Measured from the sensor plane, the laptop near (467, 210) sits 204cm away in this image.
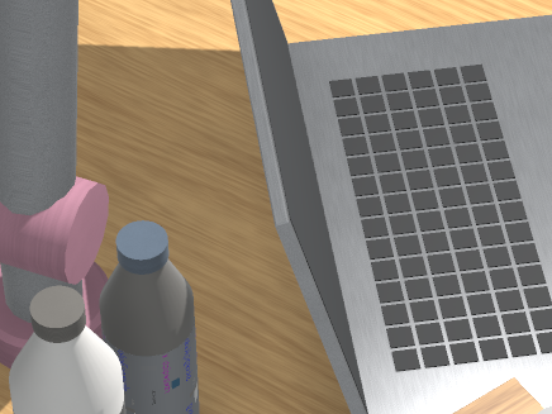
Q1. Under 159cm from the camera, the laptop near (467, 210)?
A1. No.

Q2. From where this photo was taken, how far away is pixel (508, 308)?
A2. 197cm.

